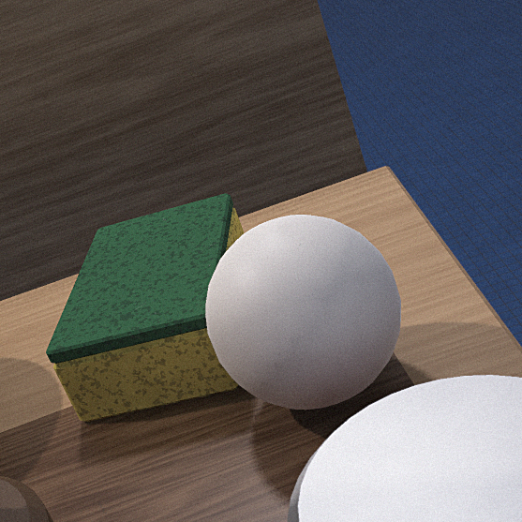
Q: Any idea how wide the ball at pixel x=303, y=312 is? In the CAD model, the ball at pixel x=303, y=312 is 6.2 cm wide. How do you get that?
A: True span ≈ 6.2 cm, as given
No estimate is needed, so the answer is 6.2 cm.
